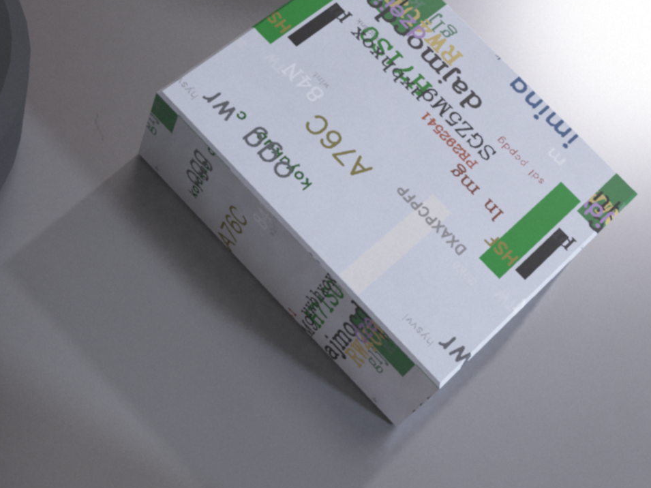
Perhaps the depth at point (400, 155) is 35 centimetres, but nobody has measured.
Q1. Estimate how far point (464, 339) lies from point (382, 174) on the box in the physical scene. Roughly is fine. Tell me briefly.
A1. The distance is about 4 centimetres.

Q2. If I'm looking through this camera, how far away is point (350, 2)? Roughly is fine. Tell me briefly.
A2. That's 30 centimetres.

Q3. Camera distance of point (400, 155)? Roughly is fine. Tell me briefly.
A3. 28 centimetres, roughly.

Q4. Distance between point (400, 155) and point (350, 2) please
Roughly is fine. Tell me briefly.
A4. About 4 centimetres.

